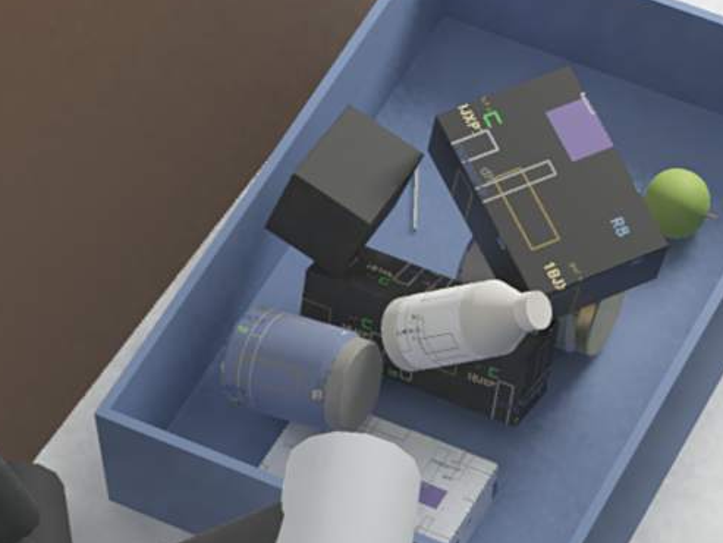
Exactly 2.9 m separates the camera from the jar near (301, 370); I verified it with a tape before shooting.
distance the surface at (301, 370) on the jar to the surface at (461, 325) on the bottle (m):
0.14
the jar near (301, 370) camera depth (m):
2.9
